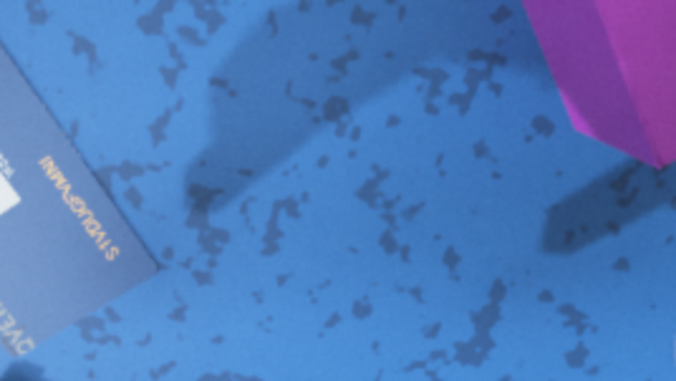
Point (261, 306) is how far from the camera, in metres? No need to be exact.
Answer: Roughly 0.2 m from the viewpoint.
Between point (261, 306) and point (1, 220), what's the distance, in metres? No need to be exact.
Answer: Around 0.08 m, point to point.
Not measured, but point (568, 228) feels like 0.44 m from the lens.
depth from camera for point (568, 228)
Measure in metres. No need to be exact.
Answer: 0.21 m.
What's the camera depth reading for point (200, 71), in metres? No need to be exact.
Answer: 0.18 m or so.
